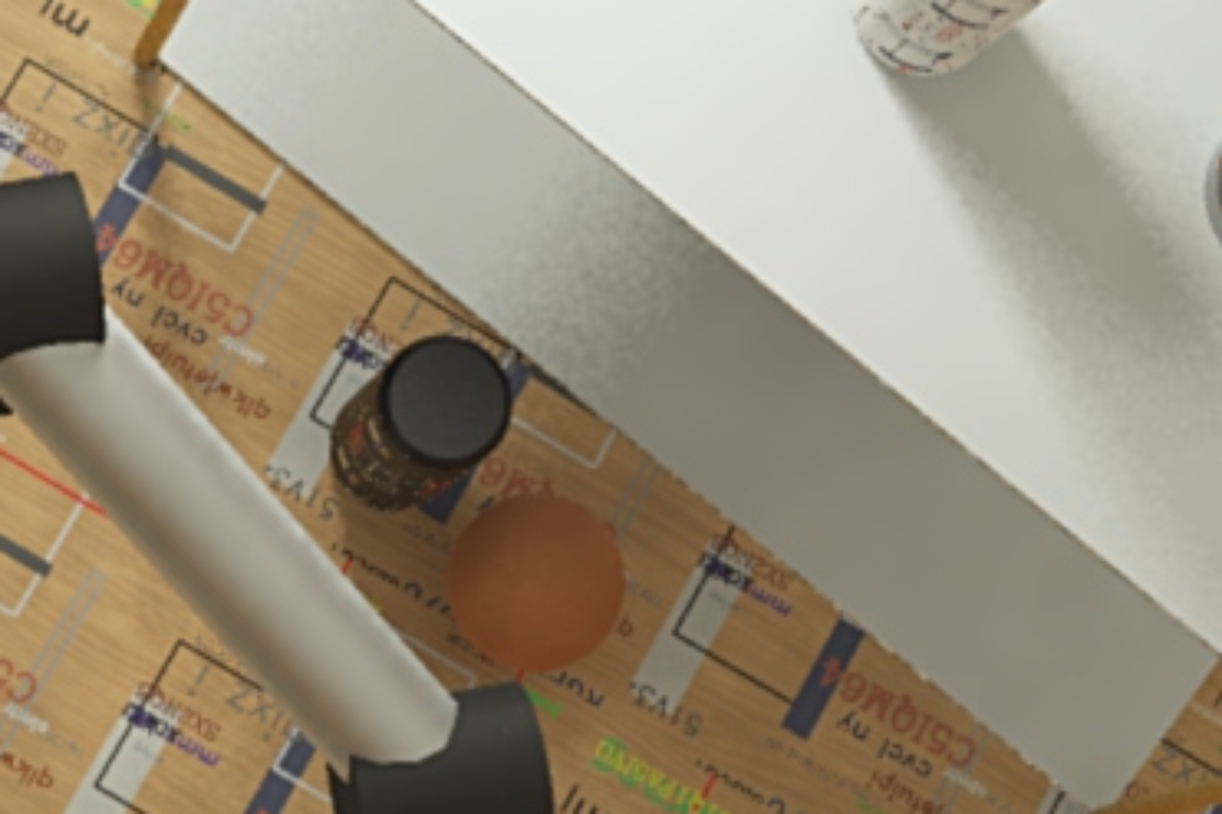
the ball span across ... 0.07 metres
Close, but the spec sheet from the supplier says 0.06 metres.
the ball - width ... 0.06 metres
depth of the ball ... 1.84 metres
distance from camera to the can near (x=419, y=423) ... 1.78 metres
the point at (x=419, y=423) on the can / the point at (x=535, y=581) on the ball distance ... 0.09 metres
